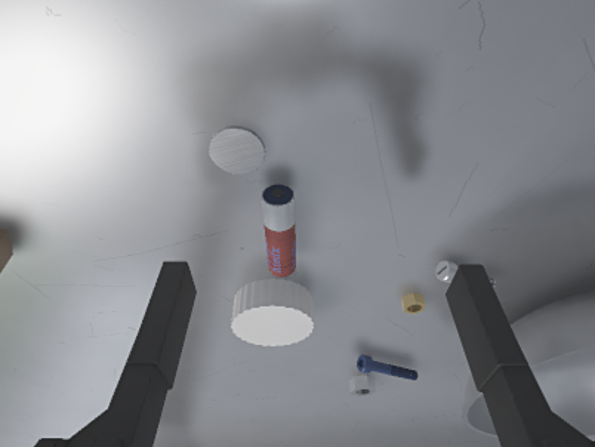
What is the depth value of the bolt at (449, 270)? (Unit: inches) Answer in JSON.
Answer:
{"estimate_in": 7.7}
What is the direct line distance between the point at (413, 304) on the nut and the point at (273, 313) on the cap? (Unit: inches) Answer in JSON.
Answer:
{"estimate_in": 3.3}
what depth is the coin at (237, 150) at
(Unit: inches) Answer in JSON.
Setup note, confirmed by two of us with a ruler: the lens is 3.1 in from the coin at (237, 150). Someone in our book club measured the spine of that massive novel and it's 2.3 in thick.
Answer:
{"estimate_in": 3.1}
